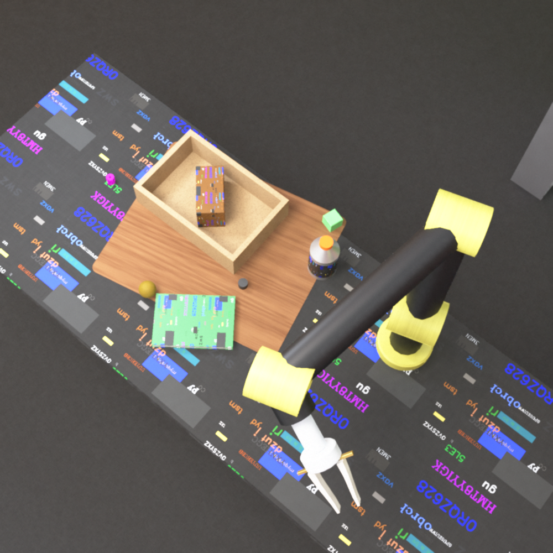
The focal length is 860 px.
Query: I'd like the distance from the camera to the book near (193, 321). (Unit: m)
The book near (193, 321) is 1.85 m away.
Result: 1.85 m.
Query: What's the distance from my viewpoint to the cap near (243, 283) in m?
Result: 1.89 m.
